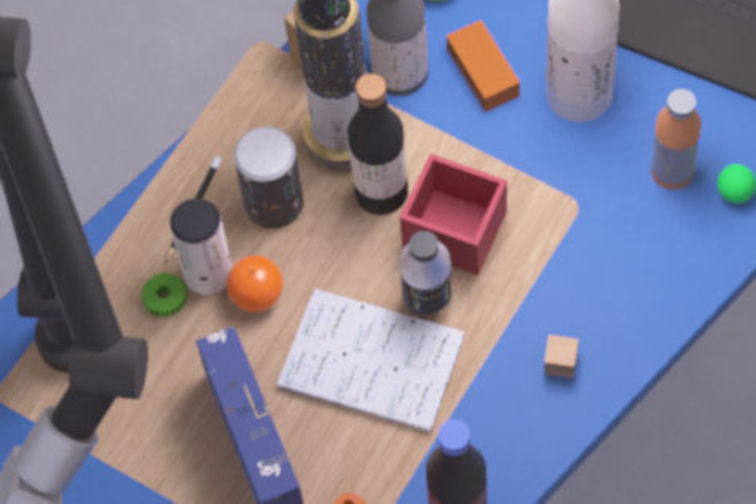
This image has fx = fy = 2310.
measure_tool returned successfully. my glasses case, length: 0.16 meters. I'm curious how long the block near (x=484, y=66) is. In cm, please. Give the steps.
Distance: about 262.7 cm
Endpoints: (460, 29), (505, 102)
Size in the image = sqrt((505 - 460)^2 + (102 - 29)^2) = 86 px
Physical size = distance * size in the image / focal length = 262.7 * 86 / 2310 = 9.8 cm
